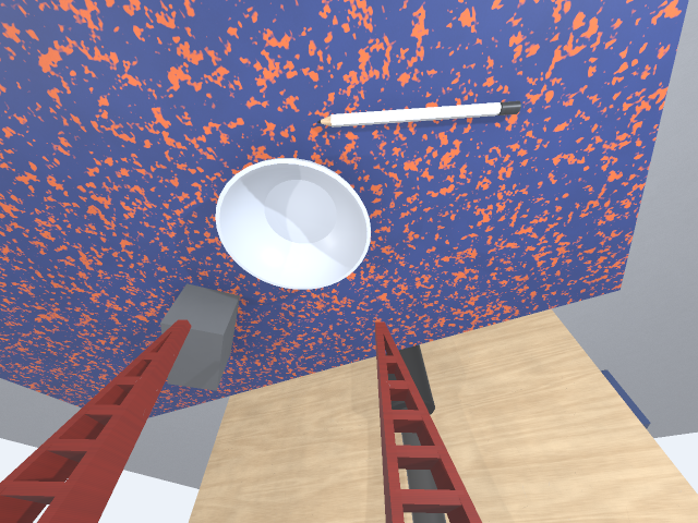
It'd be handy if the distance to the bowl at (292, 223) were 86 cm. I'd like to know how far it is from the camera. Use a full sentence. The depth at the bowl at (292, 223) is 24.8 cm.
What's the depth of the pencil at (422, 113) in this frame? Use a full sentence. In camera coordinates, the pencil at (422, 113) has a depth of 18.8 cm.
